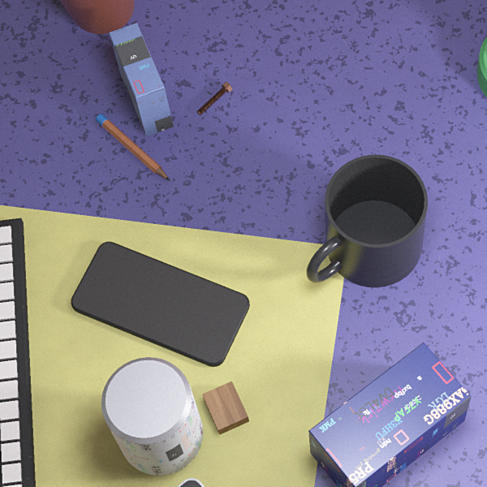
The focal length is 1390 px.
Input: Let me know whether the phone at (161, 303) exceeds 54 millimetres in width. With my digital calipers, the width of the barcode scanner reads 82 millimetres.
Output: yes
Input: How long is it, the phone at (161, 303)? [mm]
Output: 154 millimetres.
